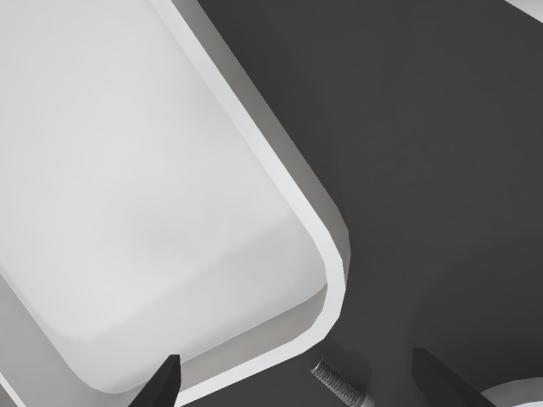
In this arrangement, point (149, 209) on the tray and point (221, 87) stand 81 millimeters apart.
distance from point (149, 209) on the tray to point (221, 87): 81 millimeters
